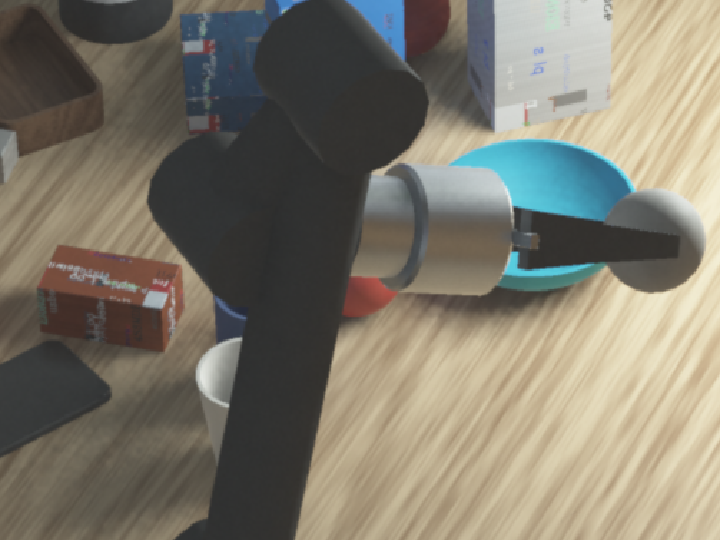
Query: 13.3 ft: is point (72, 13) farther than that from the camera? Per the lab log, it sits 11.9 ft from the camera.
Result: no
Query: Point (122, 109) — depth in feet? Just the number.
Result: 11.7
